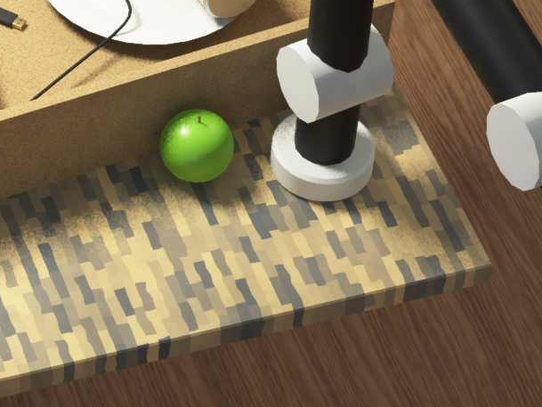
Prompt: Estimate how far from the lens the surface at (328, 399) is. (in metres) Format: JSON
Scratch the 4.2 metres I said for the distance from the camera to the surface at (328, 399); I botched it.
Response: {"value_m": 3.79}

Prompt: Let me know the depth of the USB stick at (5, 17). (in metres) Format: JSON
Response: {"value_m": 3.24}

